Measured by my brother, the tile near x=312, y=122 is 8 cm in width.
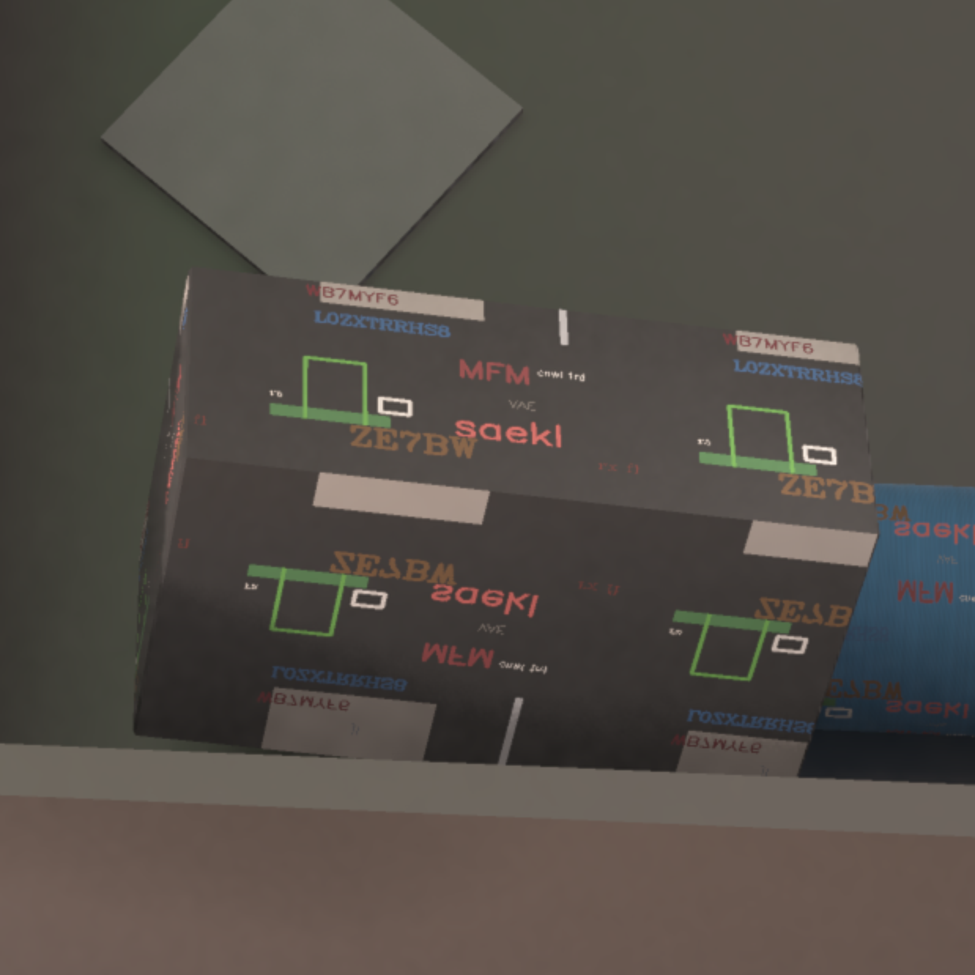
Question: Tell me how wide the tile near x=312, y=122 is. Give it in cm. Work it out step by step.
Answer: Physical span = 8.0 cm (given)
No estimate is needed, so the answer is 8.0 cm.
